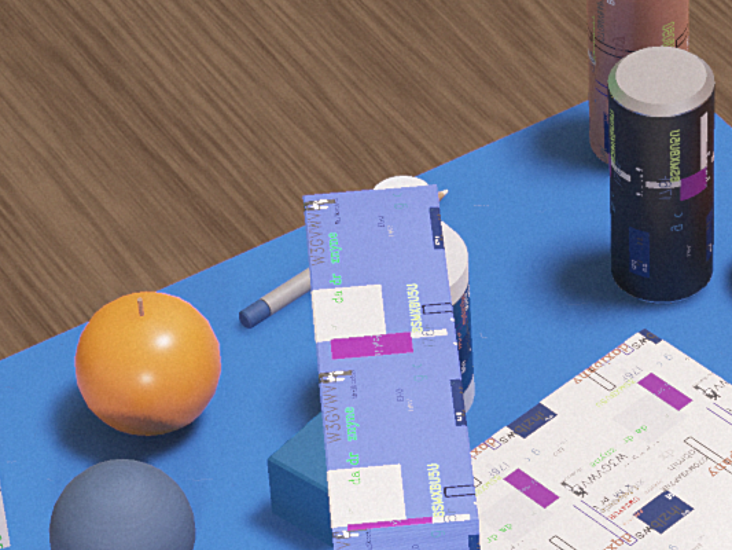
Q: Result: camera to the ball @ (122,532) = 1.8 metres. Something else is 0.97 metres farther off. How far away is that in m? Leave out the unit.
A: 2.77
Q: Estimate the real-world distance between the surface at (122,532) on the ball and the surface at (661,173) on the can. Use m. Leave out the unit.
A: 0.33
